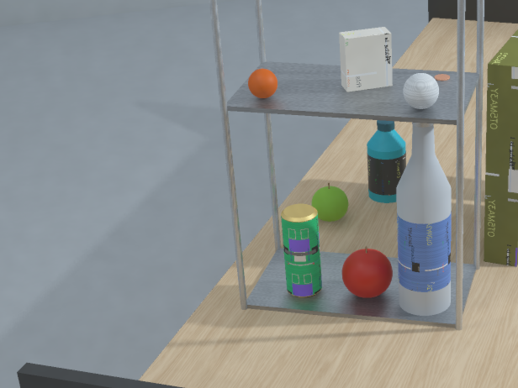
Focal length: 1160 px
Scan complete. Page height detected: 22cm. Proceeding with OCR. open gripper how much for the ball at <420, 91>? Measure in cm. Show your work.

Distance from the camera ≈ 150.3 cm
Edges: (404, 91), (438, 91)
Apparent size = 438 − 404 = 34 px
Real size = distance from the camera × apparent size ÷ focal length = 150.3 × 34 ÷ 1160 = 4.4 cm
